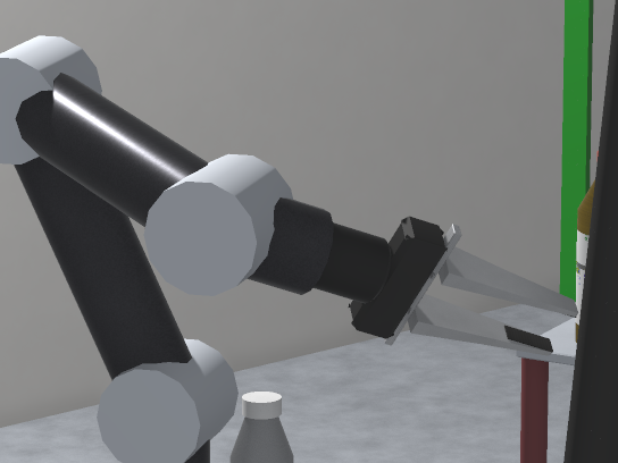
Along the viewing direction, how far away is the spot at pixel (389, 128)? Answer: approximately 5.64 meters
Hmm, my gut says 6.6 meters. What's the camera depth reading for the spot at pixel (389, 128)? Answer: approximately 5.64 meters
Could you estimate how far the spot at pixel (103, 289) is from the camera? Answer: approximately 2.57 meters
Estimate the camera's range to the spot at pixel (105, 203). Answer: approximately 2.57 meters
